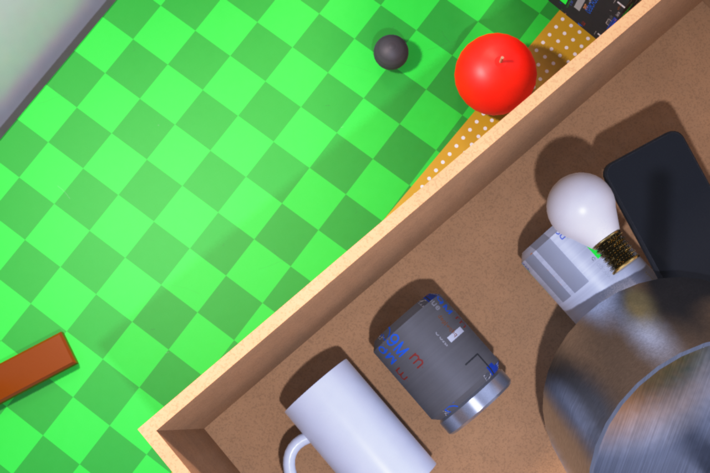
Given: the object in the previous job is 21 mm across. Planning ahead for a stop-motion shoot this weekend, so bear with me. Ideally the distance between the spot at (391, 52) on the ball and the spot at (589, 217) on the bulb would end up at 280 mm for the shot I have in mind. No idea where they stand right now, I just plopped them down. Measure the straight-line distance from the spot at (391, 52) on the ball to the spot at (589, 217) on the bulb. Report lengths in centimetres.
~24 cm

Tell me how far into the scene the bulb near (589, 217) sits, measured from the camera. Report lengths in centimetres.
~78.9 cm

